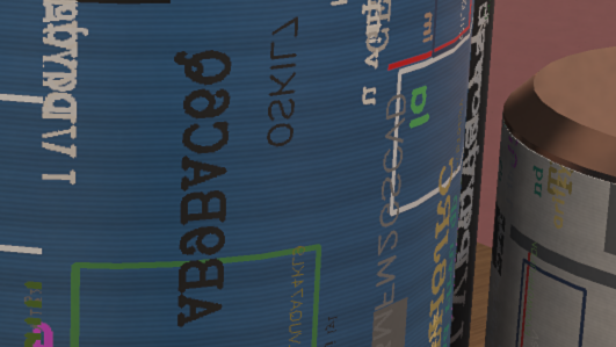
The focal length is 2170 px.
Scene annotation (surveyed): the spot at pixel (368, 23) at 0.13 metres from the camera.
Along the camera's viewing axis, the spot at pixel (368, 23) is 0.13 metres out.
